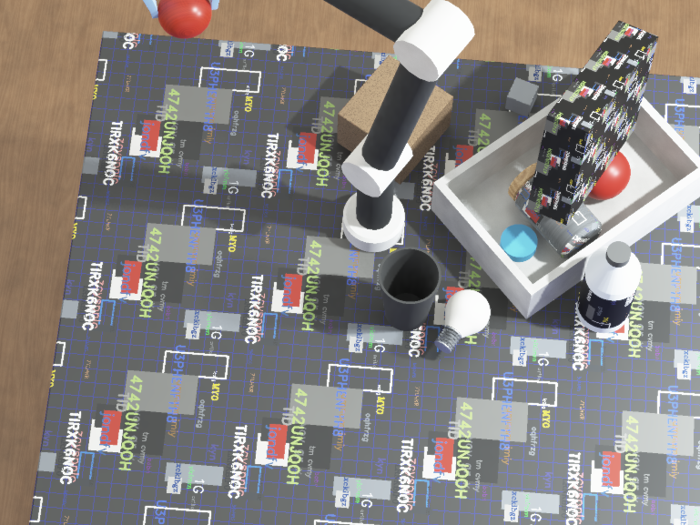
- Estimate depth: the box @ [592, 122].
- 8.8 feet
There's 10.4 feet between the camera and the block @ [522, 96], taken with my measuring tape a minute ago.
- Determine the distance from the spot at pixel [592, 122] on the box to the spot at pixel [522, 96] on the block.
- 1 foot
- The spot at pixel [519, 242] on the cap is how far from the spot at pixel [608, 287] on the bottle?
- 0.6 feet
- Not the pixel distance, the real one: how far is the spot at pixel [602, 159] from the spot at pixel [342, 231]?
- 1.2 feet
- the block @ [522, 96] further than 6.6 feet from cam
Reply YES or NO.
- YES
